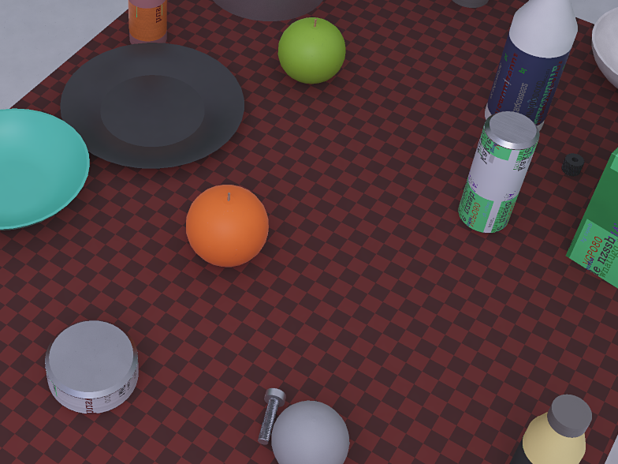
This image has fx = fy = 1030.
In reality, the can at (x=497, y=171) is 5.2cm wide.
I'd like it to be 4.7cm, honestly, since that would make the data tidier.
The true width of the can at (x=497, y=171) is 5.2cm.
